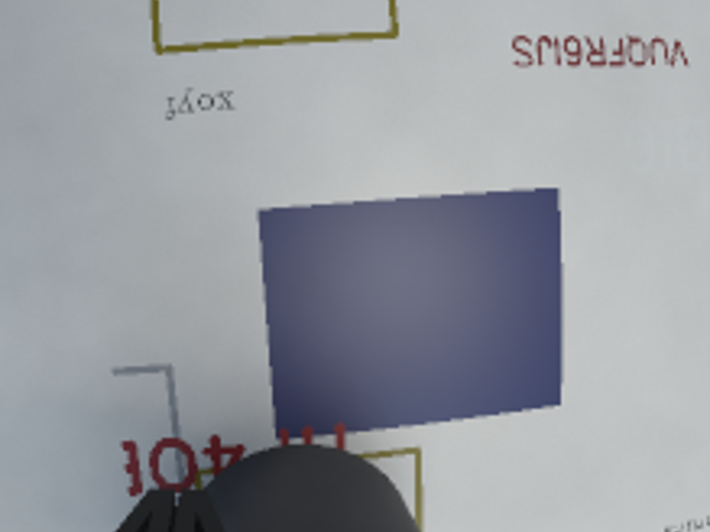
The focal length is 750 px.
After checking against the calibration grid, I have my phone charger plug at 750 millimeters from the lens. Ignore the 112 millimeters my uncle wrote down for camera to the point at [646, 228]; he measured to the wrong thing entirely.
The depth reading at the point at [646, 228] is 221 millimeters.
